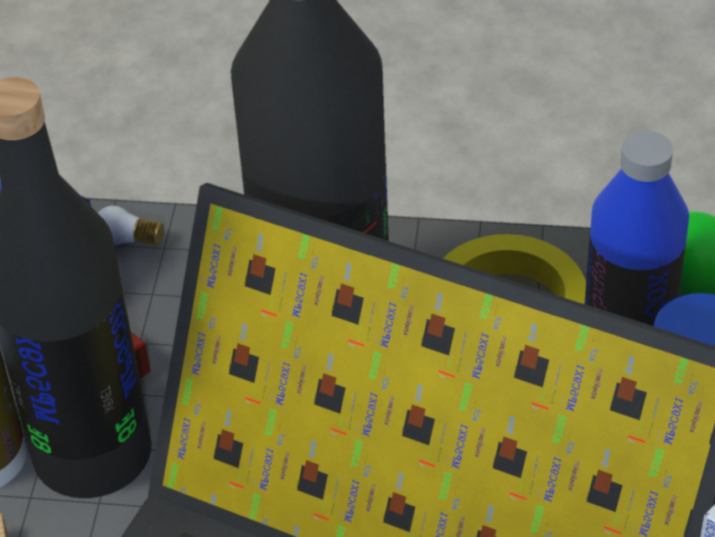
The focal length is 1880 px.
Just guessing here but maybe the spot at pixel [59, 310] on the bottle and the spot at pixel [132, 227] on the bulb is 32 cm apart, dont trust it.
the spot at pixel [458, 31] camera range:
282.3 cm.
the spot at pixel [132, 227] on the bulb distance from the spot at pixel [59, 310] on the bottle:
26.2 cm.
